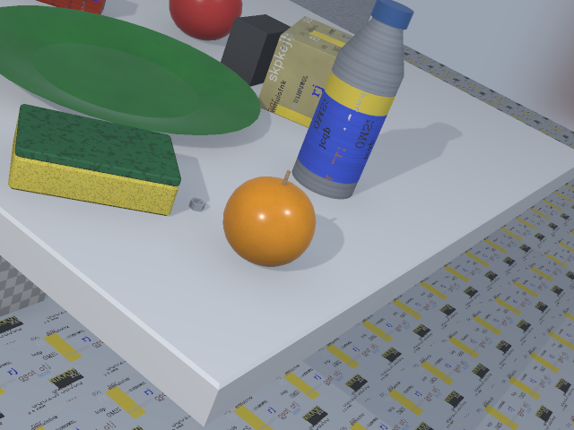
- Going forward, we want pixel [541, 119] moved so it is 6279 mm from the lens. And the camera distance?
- 4797 mm
